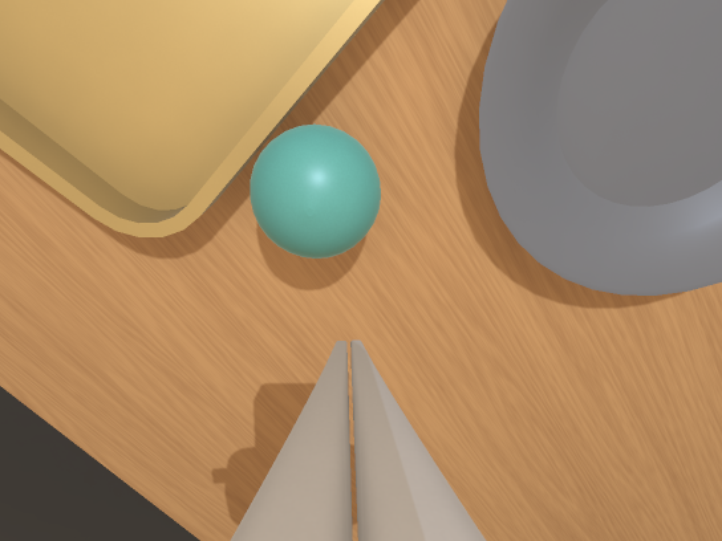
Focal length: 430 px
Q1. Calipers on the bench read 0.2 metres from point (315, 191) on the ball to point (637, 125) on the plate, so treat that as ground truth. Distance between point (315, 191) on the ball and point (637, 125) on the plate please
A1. The Euclidean distance from point (315, 191) on the ball to point (637, 125) on the plate measures 0.2 metres.

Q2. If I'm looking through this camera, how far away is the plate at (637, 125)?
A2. Seen from the camera, the plate at (637, 125) lies at a depth of 0.265 metres.

